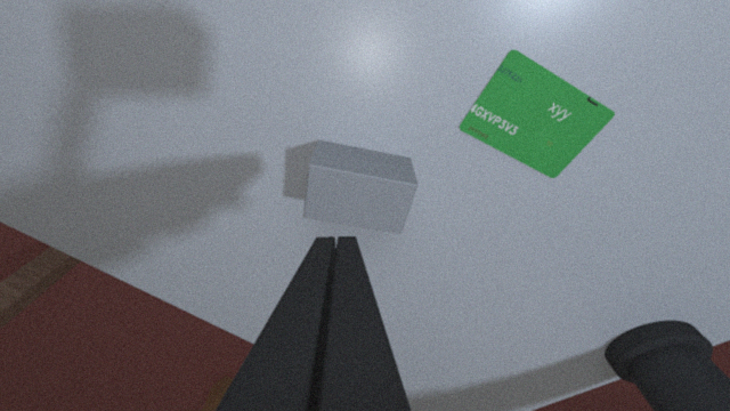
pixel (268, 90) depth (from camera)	19 centimeters
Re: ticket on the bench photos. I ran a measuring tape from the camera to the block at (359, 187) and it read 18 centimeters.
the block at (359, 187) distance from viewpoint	18 centimeters
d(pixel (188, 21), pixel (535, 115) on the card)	22 centimeters
